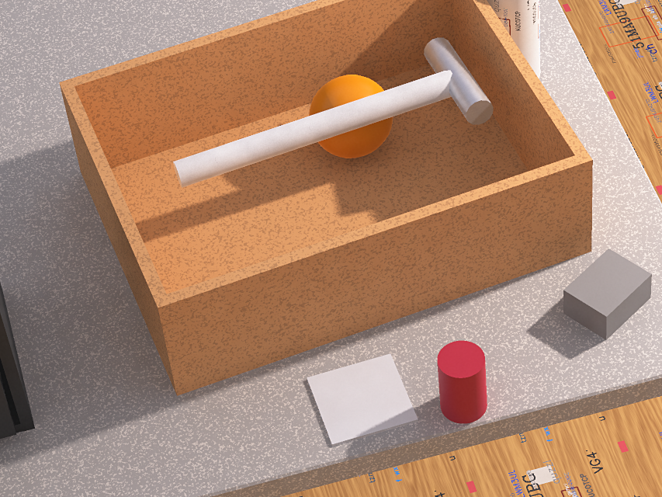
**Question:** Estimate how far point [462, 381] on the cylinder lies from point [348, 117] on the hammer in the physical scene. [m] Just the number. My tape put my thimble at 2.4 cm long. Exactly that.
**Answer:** 0.31

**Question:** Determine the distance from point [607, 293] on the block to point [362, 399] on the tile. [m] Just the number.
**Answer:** 0.23

